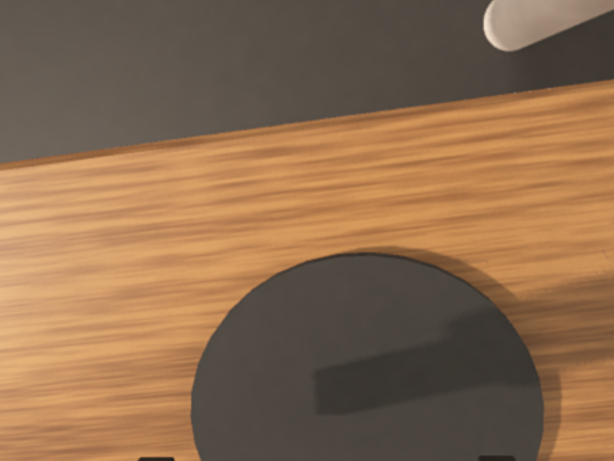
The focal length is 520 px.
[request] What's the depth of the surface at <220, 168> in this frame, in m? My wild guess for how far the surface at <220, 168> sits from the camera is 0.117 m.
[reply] About 0.145 m
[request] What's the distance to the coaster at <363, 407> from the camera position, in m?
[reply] About 0.151 m
